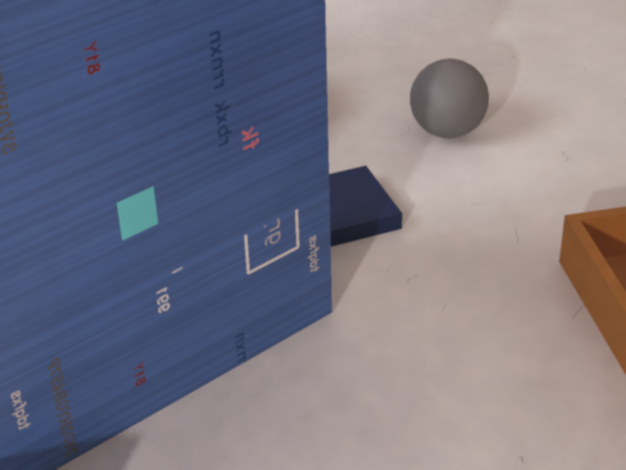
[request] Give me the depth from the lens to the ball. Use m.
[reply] The depth of the ball is 0.644 metres.
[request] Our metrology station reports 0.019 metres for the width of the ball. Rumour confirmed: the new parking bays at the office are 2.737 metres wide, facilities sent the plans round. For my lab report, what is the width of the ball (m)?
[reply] The physical width of the ball comes out to 0.019 metres.
